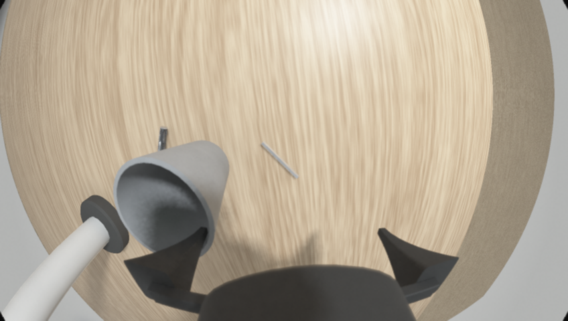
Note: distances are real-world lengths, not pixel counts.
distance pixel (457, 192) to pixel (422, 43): 7.9 inches
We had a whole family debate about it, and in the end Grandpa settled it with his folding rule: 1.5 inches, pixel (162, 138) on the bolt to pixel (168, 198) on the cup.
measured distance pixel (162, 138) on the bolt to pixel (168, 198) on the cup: 1.5 inches
